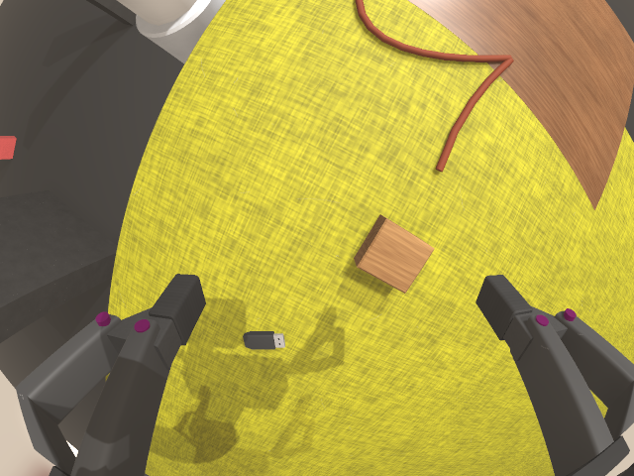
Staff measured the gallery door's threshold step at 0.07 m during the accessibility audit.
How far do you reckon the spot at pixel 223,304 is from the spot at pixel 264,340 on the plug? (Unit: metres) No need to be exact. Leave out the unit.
0.05
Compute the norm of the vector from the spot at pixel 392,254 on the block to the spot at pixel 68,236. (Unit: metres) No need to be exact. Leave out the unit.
1.36
